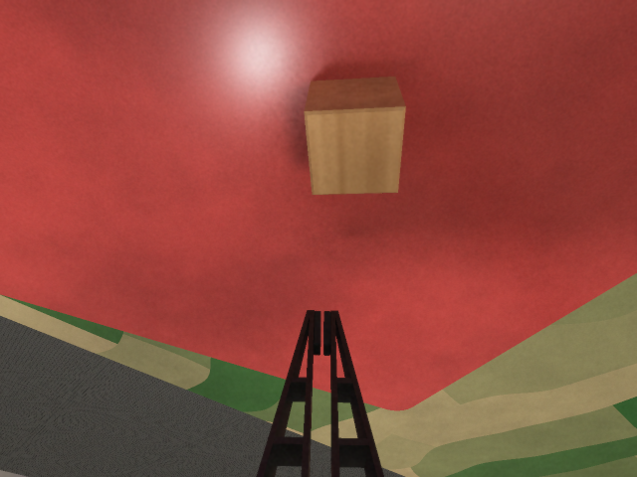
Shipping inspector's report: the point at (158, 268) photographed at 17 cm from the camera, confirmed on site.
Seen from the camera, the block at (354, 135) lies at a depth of 9.4 cm.
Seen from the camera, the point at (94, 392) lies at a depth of 195.1 cm.
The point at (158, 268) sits 17 cm from the camera.
